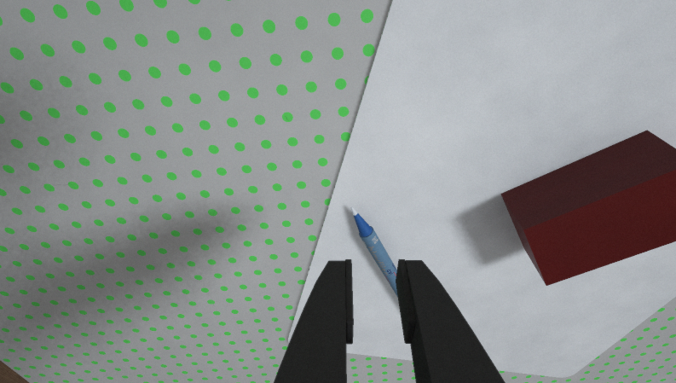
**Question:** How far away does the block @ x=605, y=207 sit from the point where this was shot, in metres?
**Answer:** 0.197 meters

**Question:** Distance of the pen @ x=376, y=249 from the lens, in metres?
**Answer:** 0.25 meters

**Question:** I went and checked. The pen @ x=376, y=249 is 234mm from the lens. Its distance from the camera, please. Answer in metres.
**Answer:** 0.234 meters

